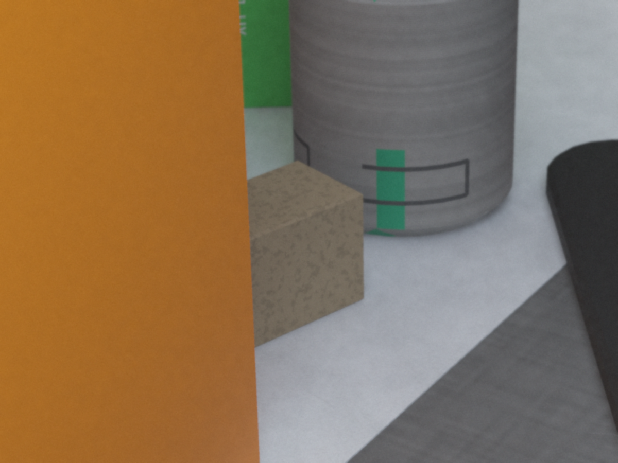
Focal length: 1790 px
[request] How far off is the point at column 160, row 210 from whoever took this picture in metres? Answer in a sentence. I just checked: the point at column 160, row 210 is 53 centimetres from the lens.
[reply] The camera sees the point at column 160, row 210 at a depth of 0.53m.
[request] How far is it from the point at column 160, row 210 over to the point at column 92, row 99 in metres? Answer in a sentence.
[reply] The Euclidean distance from the point at column 160, row 210 to the point at column 92, row 99 measures 0.059m.
